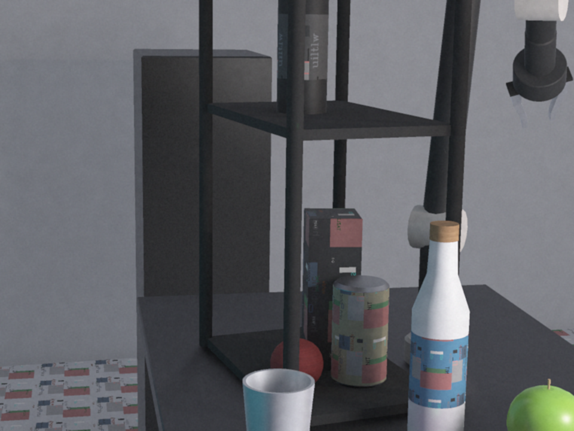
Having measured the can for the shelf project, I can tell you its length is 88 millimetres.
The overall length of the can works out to 88 millimetres.
